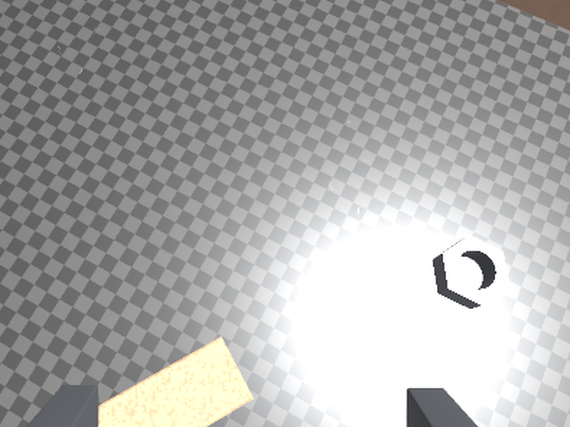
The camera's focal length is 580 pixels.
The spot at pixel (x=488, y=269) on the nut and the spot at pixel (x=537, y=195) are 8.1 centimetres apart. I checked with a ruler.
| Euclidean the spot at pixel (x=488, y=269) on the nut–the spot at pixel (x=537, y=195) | 8.1 centimetres. |
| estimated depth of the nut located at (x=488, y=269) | 44.5 centimetres. |
